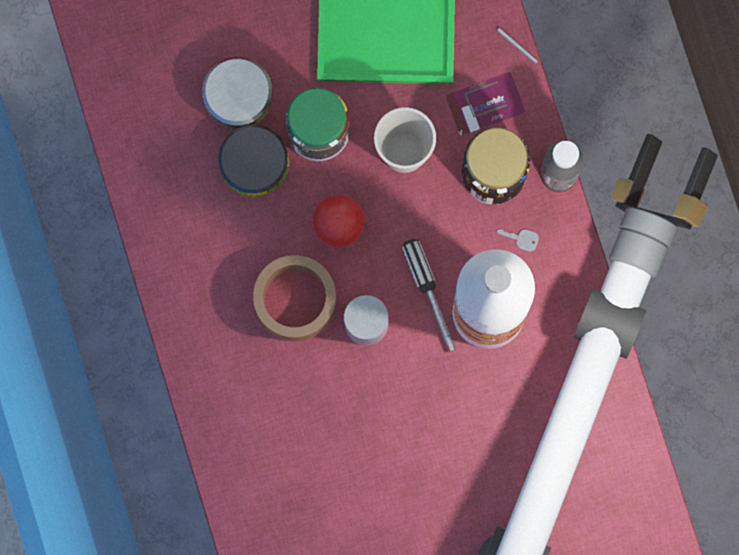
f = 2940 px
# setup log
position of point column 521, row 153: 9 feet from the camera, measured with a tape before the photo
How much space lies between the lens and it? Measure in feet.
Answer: 9 feet.
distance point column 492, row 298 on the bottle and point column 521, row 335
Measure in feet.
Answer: Roughly 0.7 feet.
